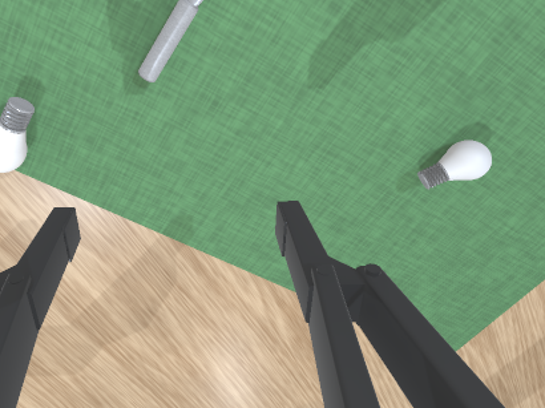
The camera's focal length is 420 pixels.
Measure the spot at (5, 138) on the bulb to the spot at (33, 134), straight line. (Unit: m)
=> 0.023 m.
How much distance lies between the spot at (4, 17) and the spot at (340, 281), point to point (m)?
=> 0.194 m.
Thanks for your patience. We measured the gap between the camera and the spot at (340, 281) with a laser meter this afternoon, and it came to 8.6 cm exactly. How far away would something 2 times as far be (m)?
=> 0.172 m.
